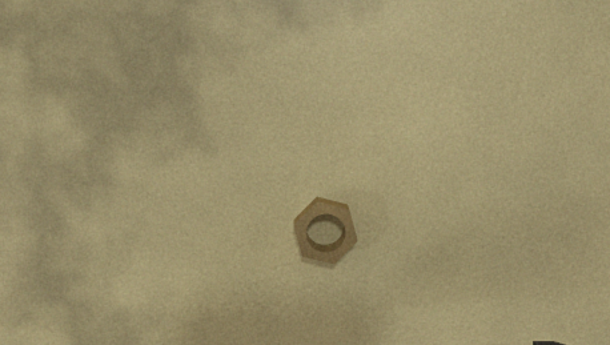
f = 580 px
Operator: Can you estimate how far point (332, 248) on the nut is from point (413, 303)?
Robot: Estimated: 25 mm.
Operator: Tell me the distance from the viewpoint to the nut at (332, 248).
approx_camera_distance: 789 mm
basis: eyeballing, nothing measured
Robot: The camera is 131 mm from the nut at (332, 248).
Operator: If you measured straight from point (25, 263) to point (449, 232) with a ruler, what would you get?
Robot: 96 mm or so.
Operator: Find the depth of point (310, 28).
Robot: Approximately 129 mm.
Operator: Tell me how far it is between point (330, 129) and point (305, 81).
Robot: That's roughly 12 mm.
